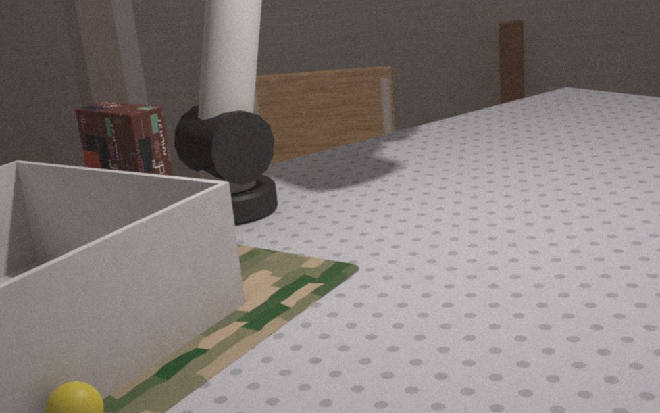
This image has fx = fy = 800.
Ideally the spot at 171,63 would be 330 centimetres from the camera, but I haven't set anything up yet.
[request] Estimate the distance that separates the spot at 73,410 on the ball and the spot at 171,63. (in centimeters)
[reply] 345.9
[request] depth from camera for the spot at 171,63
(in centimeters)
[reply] 384.3
